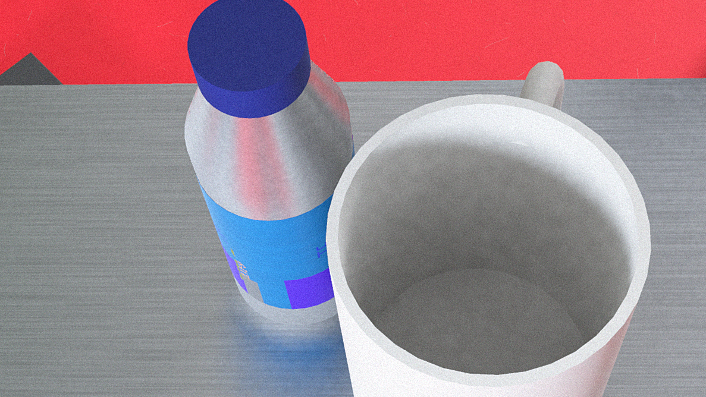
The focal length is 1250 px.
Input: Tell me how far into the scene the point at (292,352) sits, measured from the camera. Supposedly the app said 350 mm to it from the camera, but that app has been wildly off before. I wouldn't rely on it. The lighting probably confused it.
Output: 422 mm
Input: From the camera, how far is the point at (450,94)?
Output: 464 mm
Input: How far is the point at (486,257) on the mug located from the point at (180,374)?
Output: 110 mm
